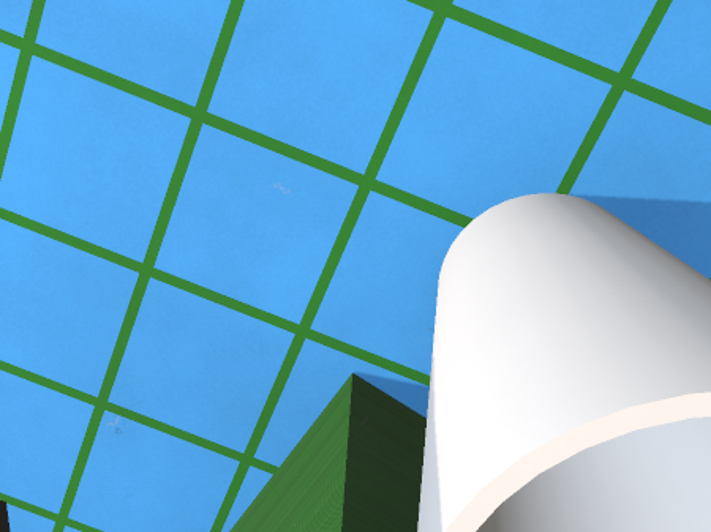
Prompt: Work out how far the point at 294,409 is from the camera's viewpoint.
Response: 0.219 m

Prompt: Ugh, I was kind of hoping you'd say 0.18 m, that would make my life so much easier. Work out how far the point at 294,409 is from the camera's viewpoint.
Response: 0.219 m

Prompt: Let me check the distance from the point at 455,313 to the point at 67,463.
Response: 0.137 m

